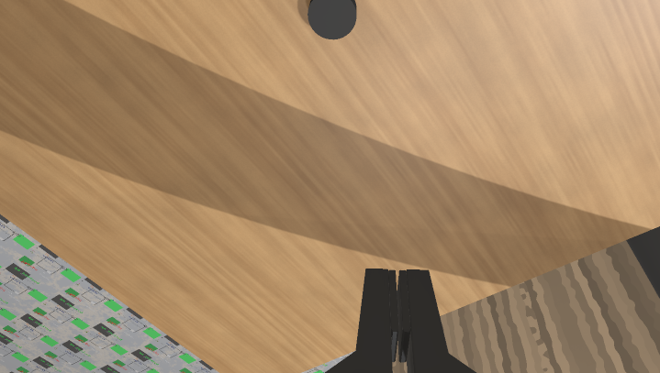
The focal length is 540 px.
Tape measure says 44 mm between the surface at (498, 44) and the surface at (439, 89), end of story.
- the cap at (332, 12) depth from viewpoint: 302 mm
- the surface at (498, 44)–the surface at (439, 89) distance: 44 mm
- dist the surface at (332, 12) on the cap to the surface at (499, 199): 183 mm
